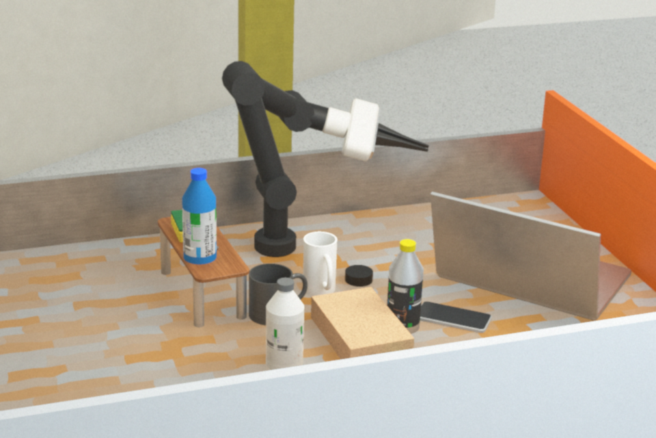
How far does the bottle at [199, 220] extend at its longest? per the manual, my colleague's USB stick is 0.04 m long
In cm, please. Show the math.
Depth ≈ 235.4 cm
Opposite edges: (199, 168), (199, 263)
Apparent size = 263 - 168 = 95 px
Focal length ≈ 1250 px
True size = depth × apparent size / focal length = 235.4 × 95 / 1250 = 17.9 cm
